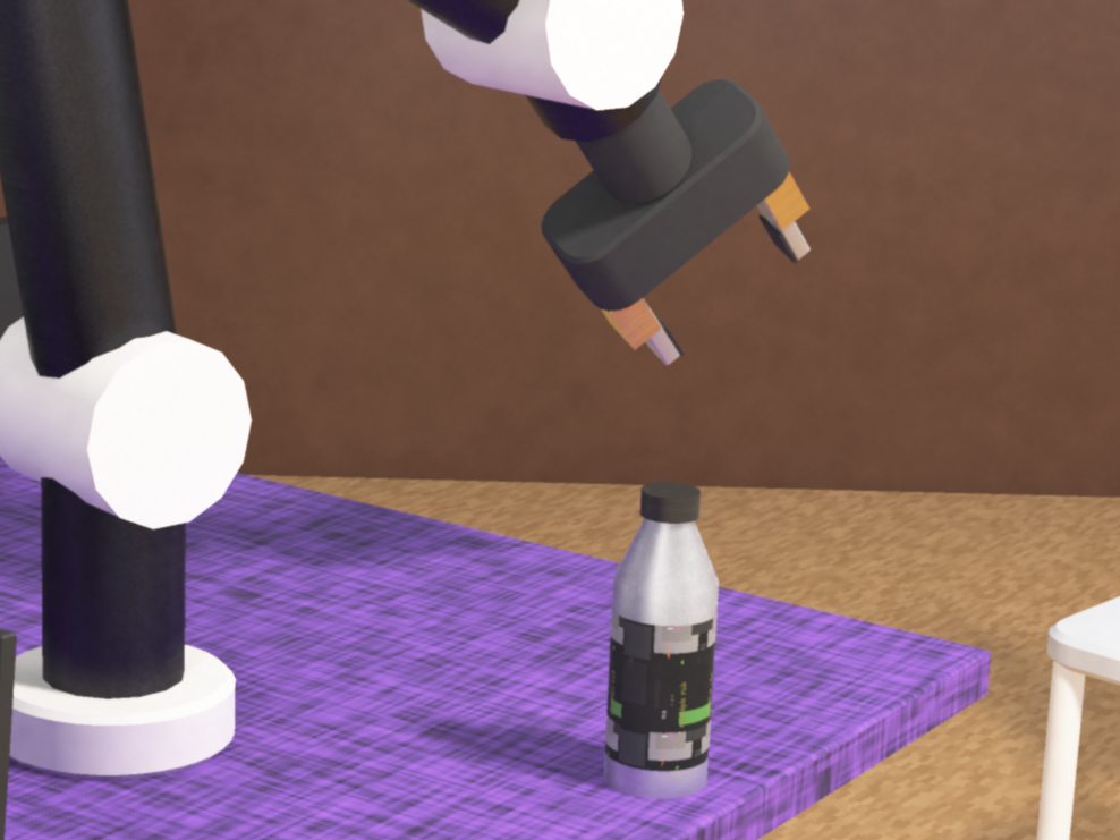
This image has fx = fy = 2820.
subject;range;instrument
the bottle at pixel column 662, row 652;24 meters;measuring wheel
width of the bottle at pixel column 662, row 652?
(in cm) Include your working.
24 meters can't be right, so I'll go by the picture.
Distance ≈ 142.5 cm
Endpoints: (610, 637), (714, 643)
Apparent size = √((714 − 610)² + (643 − 637)²) = 104 px
Actual size = distance × apparent size ÷ focal length = 142.5 × 104 ÷ 2820 = 5.3 cm
